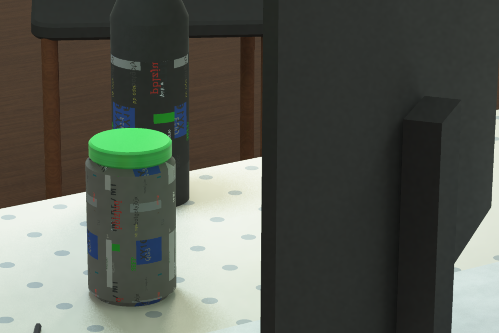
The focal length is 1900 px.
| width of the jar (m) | 0.08 |
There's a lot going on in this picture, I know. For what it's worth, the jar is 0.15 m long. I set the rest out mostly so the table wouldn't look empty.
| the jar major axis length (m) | 0.15 |
